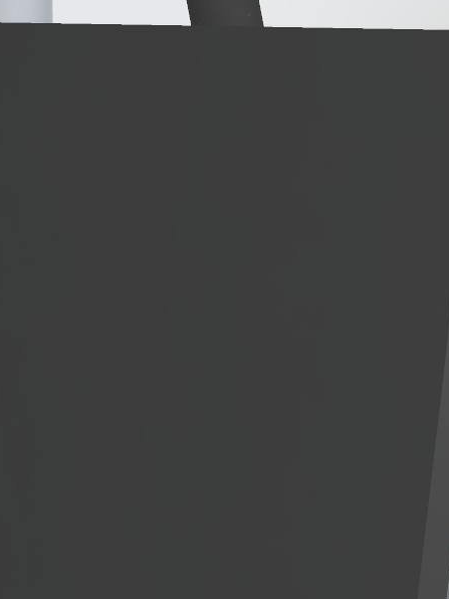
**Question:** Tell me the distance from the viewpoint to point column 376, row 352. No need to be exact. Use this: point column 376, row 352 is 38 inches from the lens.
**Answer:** 38 inches.

